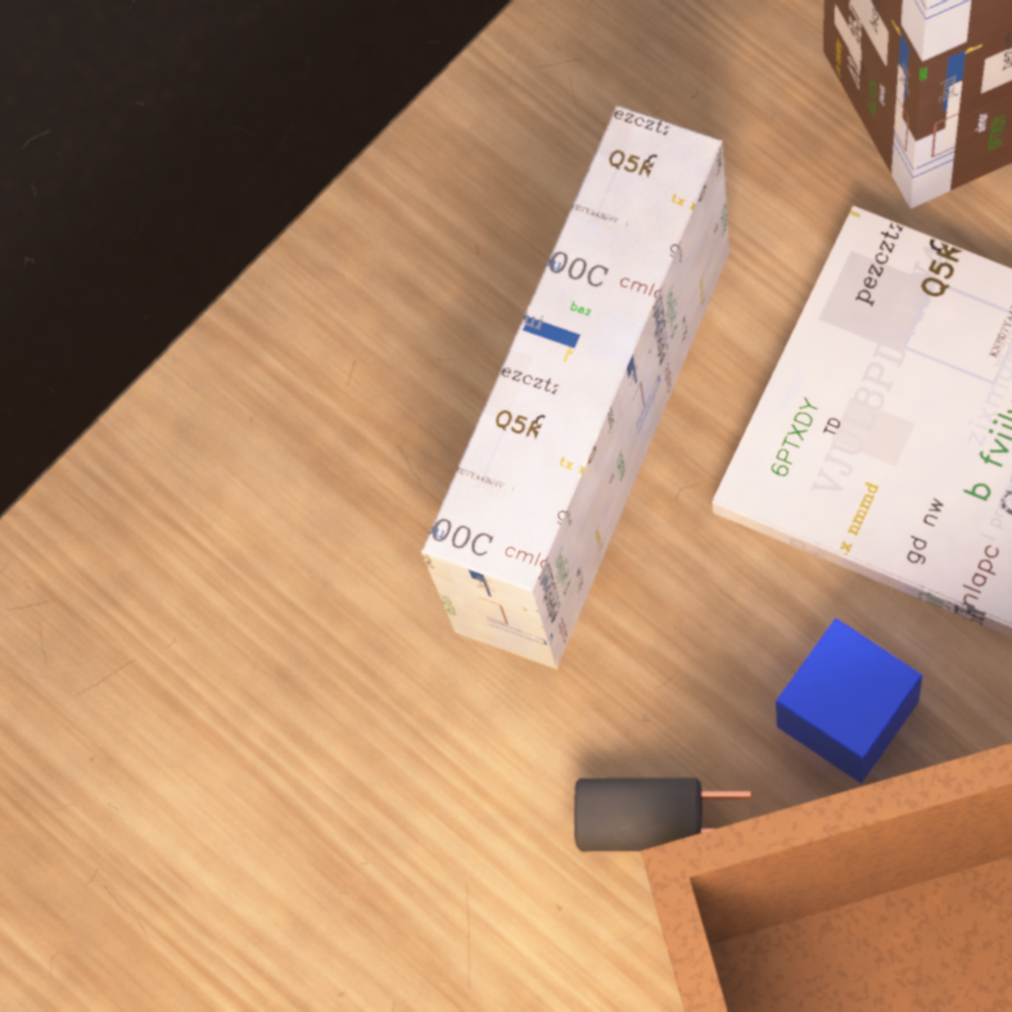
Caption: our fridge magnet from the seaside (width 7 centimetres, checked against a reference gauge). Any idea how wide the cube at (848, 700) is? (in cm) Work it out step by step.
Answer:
Distance from the camera ≈ 92.8 cm
Edge pixels: (801, 668), (896, 733)
Size in pixels = √((896 - 801)² + (733 - 668)²) = 115 px
Focal length ≈ 2780 px
True size = distance from the camera × size in pixels / focal length = 92.8 × 115 / 2780 = 3.8 cm
